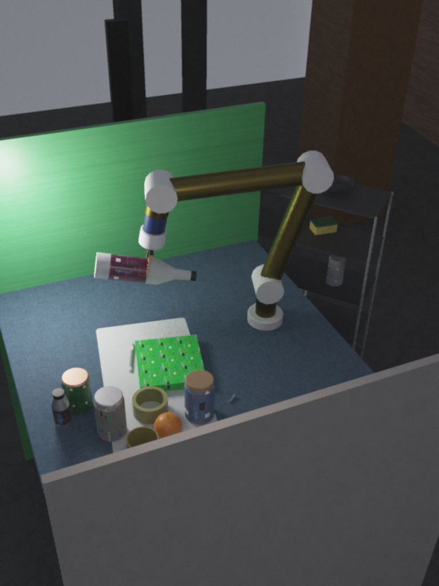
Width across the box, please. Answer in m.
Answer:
Approximately 0.19 meters
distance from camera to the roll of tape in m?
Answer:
Approximately 1.86 meters
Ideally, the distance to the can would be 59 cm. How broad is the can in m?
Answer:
Approximately 0.07 meters
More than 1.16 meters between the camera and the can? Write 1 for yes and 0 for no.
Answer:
1
